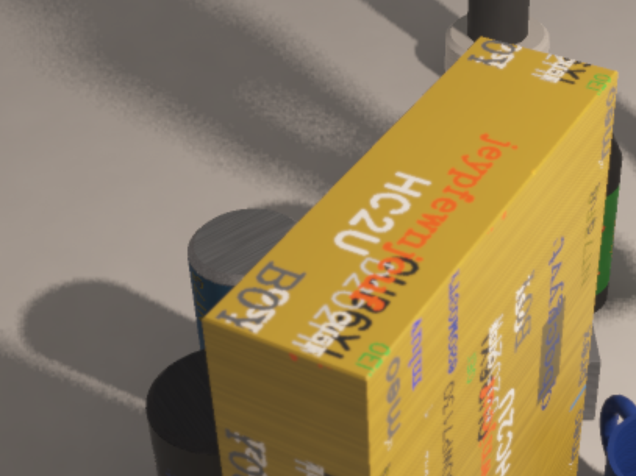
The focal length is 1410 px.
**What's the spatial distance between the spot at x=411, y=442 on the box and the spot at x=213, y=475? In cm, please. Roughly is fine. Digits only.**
24

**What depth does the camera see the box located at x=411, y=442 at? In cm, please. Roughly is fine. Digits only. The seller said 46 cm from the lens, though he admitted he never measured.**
45

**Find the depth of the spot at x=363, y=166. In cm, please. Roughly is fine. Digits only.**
48

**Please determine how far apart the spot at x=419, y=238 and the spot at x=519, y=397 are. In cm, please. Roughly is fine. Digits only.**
12

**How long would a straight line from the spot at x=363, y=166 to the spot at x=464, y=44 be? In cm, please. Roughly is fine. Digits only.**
62

